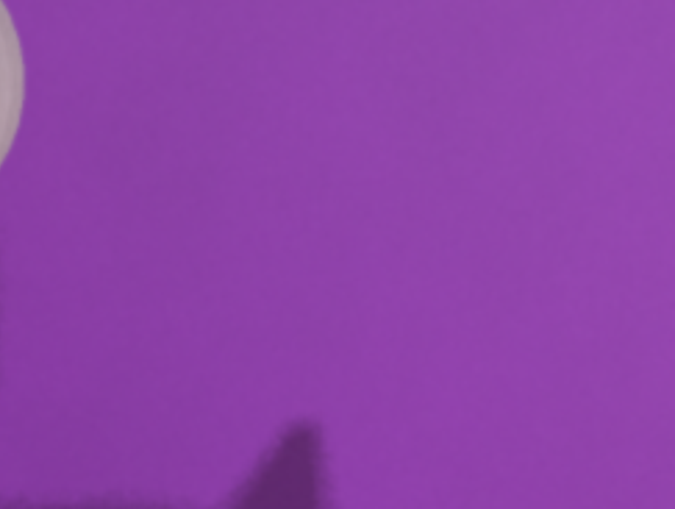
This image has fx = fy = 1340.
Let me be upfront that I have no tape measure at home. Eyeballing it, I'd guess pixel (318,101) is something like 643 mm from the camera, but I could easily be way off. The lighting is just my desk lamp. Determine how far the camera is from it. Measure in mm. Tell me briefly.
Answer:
225 mm or so.
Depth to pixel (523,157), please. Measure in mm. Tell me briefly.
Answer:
Around 231 mm.
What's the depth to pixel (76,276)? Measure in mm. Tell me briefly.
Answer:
Estimated at 225 mm.
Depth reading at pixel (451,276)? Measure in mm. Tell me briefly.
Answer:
Its depth is about 233 mm.
